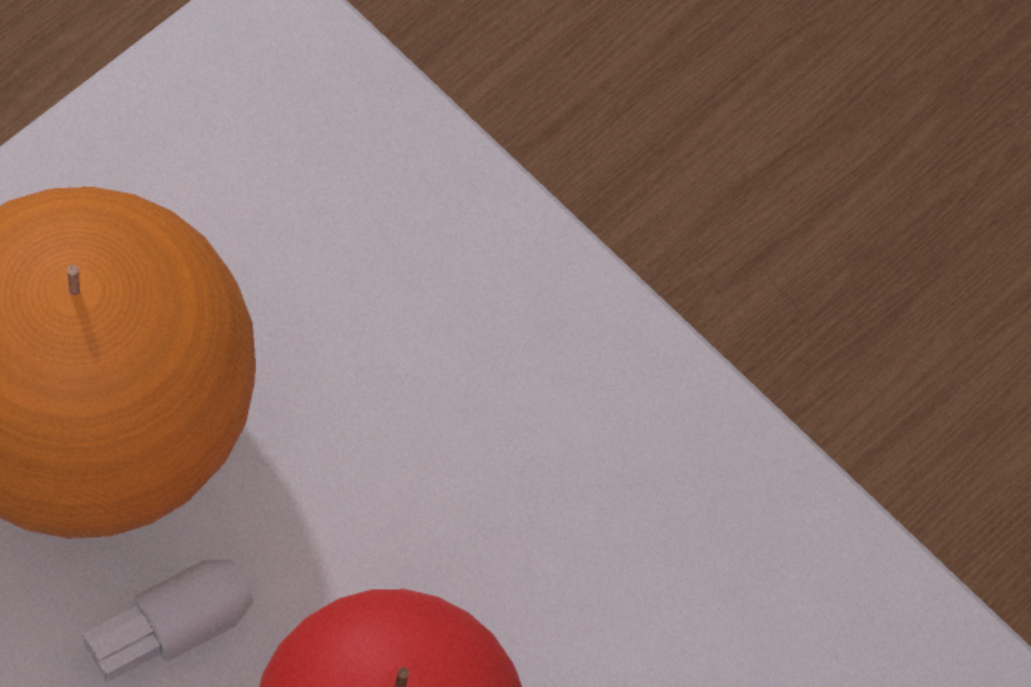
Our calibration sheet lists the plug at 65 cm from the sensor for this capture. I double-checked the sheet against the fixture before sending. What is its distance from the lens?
The depth is 65 cm.
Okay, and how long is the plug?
4 cm.
